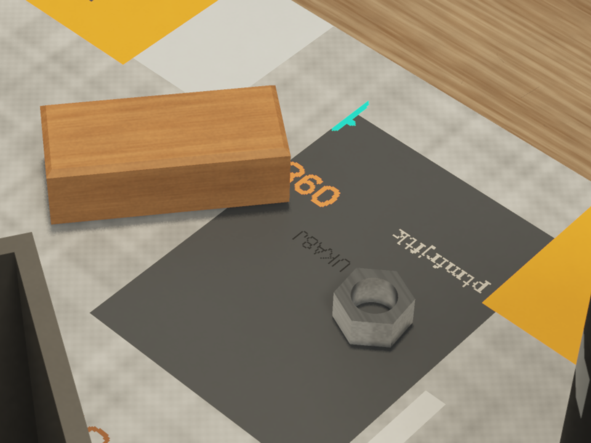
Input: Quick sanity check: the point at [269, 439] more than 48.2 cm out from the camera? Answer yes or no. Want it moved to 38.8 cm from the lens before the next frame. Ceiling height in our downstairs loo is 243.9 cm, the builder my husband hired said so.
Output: No
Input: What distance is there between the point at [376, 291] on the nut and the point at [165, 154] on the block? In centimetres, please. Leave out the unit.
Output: 5.9
